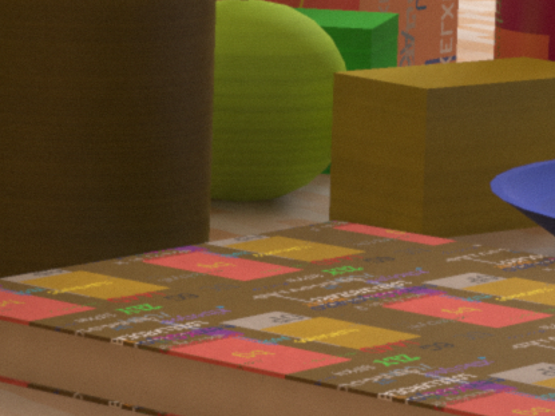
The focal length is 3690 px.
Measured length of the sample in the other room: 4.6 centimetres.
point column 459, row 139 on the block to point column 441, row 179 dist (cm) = 1.2
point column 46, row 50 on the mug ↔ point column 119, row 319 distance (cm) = 12.3
